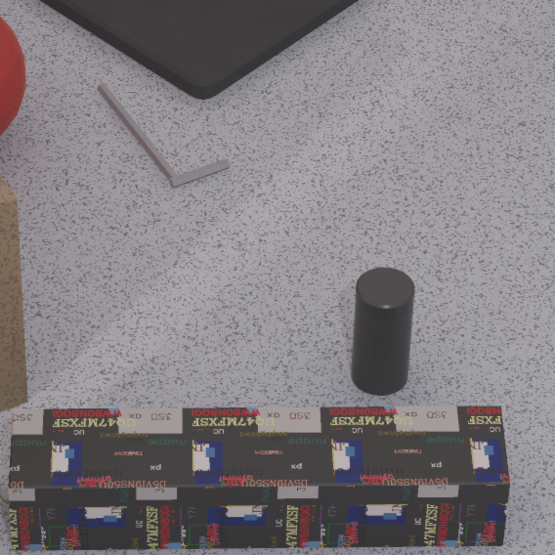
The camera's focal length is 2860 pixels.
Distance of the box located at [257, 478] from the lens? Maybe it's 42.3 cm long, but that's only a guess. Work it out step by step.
Actual size ≈ 20.3 cm
Opposite edges: (9, 479), (508, 476)
Size in the image = √((508 - 9)² + (479 - 476)²) = 499 px
Distance = focal length · actual size / size in the image = 2860 · 20.3 / 499 = 116.3 cm
